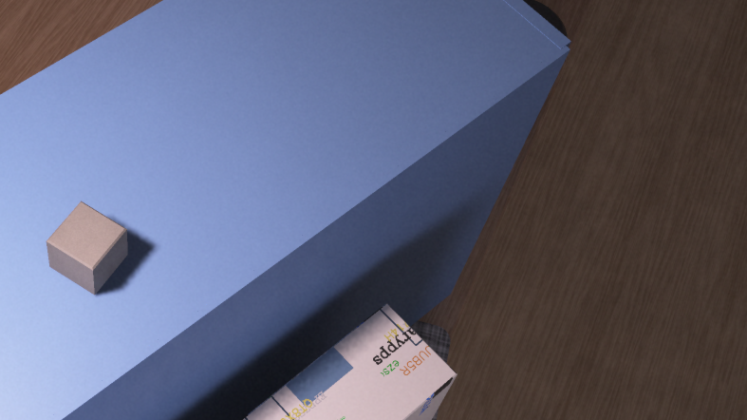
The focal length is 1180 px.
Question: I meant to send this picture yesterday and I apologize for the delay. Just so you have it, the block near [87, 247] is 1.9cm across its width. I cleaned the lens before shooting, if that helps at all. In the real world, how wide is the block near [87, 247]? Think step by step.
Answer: Physical size = 1.9 cm (given)
So the width is 1.9 cm.
